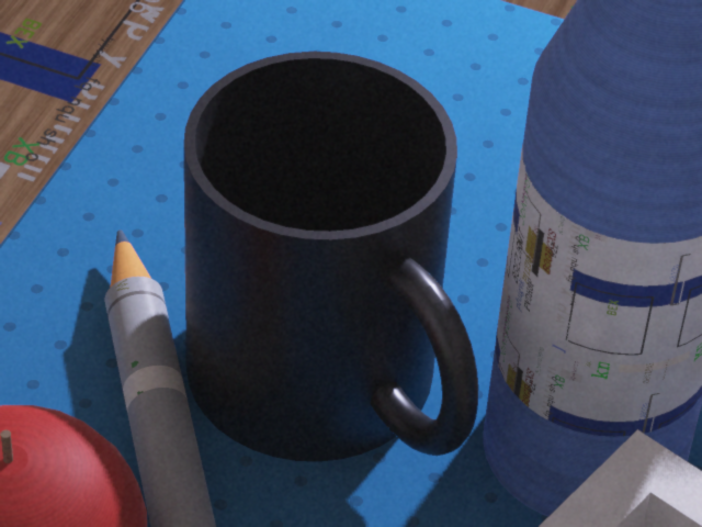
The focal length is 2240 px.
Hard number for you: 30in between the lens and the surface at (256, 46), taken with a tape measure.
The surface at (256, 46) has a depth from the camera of 30in.
